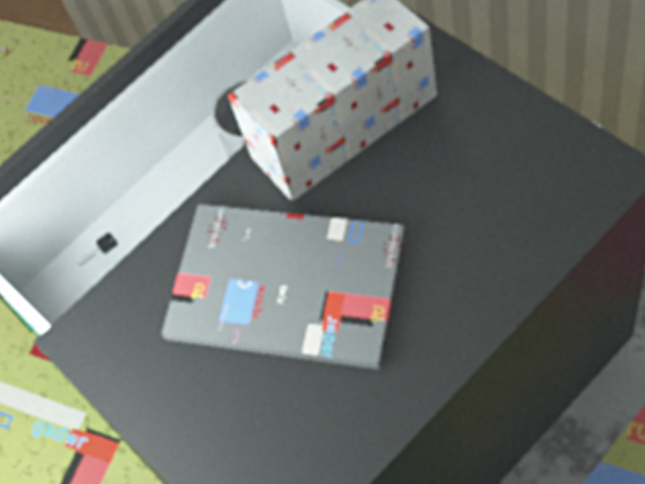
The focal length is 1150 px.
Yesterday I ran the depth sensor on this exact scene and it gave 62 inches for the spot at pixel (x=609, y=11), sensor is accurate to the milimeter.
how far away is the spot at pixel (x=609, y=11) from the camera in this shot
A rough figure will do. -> 62 inches
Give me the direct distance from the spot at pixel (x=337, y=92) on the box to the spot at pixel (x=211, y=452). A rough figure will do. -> around 12 inches
